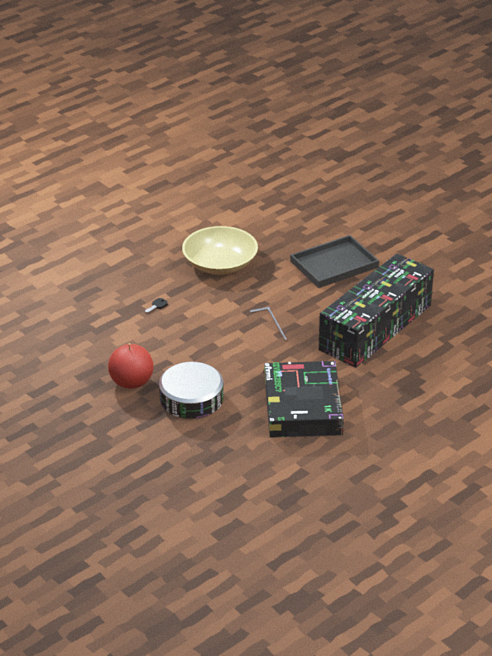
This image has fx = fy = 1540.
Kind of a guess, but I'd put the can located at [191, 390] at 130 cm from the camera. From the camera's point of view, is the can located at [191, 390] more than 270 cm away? No.
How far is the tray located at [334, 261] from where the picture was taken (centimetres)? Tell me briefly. The depth of the tray located at [334, 261] is 231 cm.
